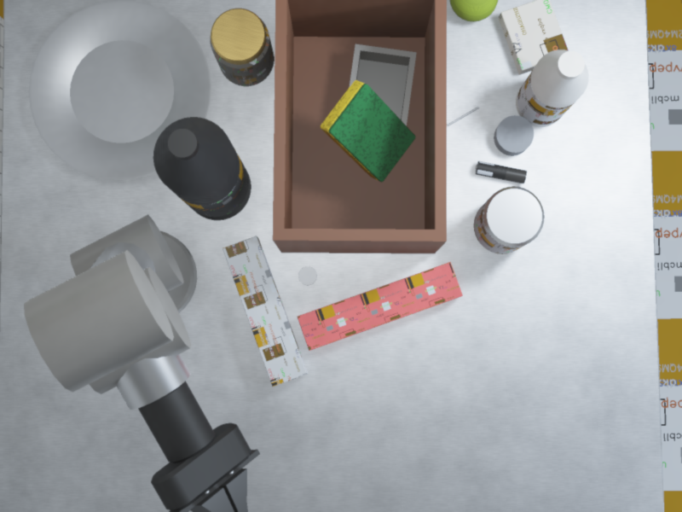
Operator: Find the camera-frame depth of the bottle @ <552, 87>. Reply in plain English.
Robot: The distance between the lens and the bottle @ <552, 87> is 128 cm.
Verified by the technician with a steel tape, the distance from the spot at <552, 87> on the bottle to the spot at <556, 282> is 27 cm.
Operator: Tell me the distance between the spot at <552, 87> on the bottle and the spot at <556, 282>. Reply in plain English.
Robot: The vector from the spot at <552, 87> on the bottle to the spot at <556, 282> has a length of 27 cm.
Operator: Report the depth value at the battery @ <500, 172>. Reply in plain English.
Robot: Along the camera's viewing axis, the battery @ <500, 172> is 140 cm out.
